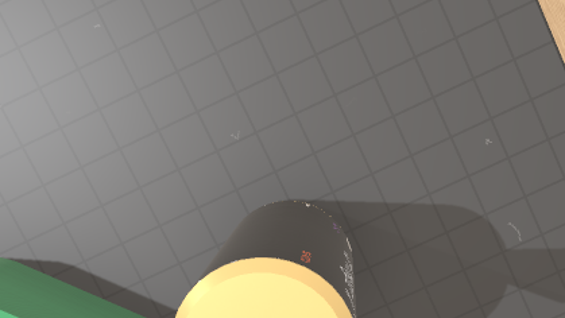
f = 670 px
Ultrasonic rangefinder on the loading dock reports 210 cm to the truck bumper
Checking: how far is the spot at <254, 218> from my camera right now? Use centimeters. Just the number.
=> 31
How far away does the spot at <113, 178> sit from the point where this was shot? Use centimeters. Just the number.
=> 35.3
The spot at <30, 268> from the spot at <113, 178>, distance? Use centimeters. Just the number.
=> 6.6
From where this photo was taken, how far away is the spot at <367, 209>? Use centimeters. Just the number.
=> 34.4
